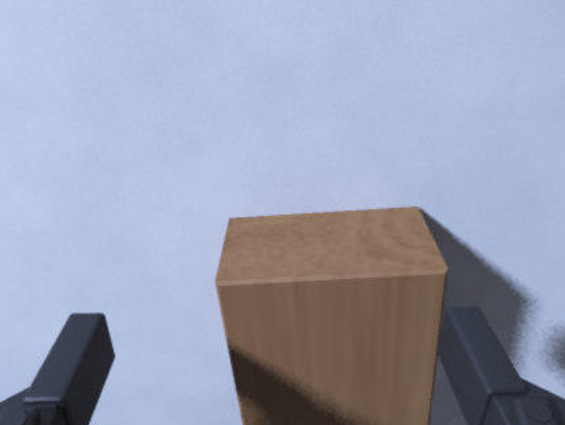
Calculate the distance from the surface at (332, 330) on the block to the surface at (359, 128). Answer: about 60 mm
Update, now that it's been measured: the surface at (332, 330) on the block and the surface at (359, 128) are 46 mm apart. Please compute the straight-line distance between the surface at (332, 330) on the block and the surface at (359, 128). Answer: 46 mm
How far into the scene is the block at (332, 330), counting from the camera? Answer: about 100 mm
